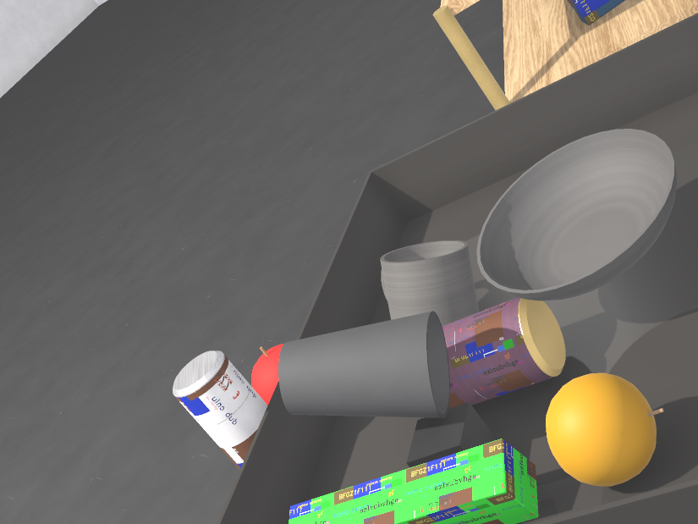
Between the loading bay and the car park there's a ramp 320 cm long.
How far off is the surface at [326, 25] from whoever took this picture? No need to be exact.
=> 228 cm from the camera.
